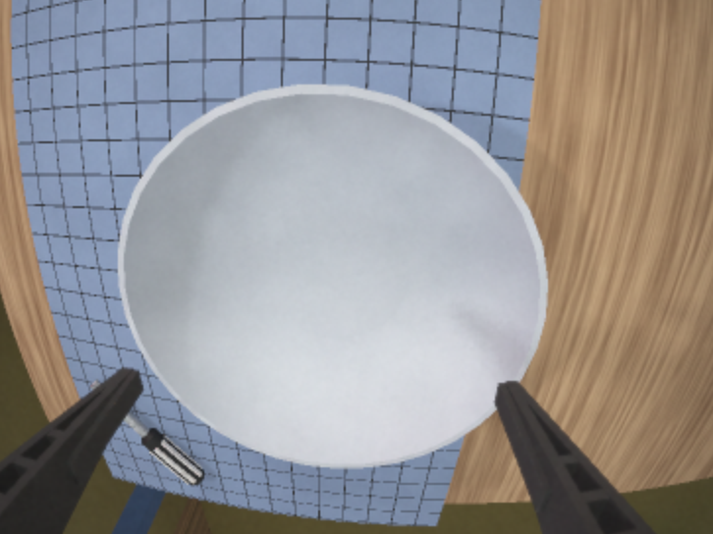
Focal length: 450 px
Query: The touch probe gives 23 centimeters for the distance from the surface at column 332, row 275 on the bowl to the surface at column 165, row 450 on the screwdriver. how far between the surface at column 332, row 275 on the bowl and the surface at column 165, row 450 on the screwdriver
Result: 23 centimeters
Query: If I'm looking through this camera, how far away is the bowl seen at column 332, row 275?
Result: 27.3 centimeters
